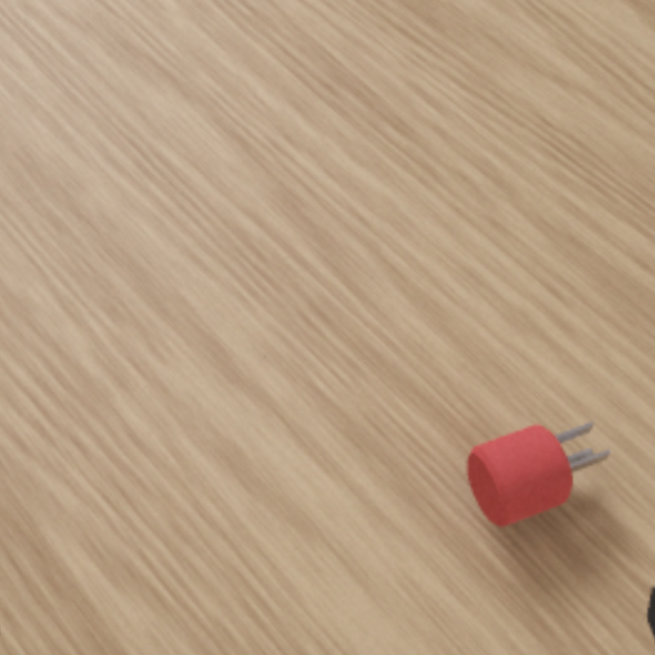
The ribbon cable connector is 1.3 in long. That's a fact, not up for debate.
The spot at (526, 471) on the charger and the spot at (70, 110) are 11.4 in apart.
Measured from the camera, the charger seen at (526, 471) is 13.1 in away.
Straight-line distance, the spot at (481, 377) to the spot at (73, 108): 9.6 in.
